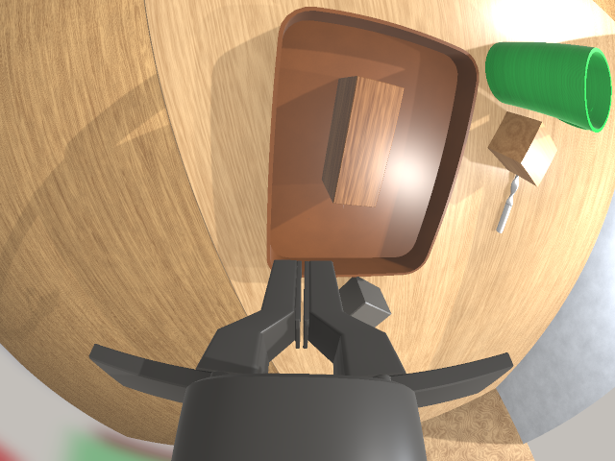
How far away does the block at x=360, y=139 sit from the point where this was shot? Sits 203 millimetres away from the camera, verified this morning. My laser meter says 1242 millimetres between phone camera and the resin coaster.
203 millimetres, going by the figure you gave.
